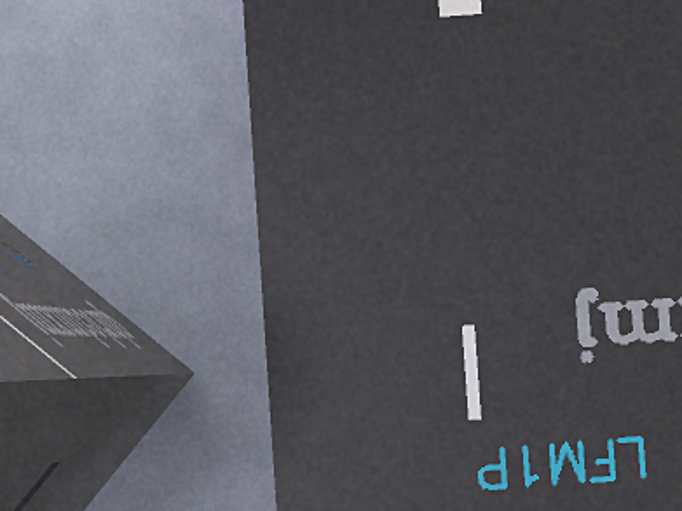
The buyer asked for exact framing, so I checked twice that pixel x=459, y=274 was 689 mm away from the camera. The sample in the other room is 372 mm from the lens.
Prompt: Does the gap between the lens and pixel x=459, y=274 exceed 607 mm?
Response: yes

